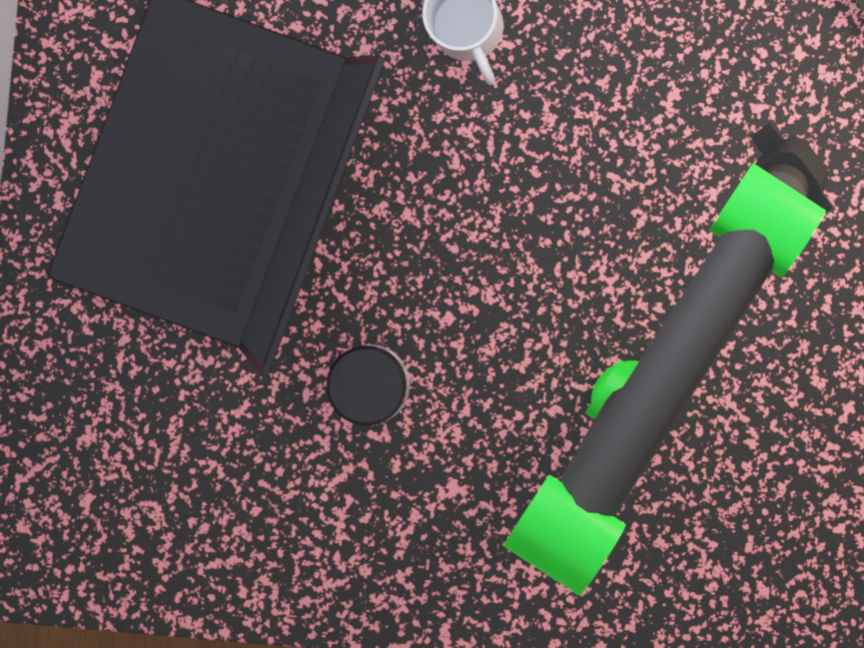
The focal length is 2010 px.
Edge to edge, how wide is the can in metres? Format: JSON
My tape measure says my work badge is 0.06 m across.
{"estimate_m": 0.09}
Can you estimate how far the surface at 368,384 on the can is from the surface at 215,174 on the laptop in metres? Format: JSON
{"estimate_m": 0.28}
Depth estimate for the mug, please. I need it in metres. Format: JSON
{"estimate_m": 2.15}
